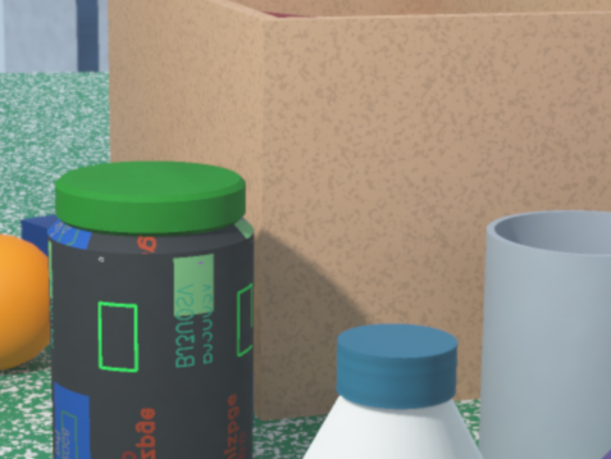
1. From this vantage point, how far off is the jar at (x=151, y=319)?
Estimated at 61.9 centimeters.
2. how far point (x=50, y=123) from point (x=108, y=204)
About 87.3 centimeters.
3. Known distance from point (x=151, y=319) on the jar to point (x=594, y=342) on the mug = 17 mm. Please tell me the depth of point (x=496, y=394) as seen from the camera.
Maybe 67.3 centimeters.
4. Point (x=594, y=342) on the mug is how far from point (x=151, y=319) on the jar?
About 16.6 centimeters, going by the photo. Is 17 mm a typo?
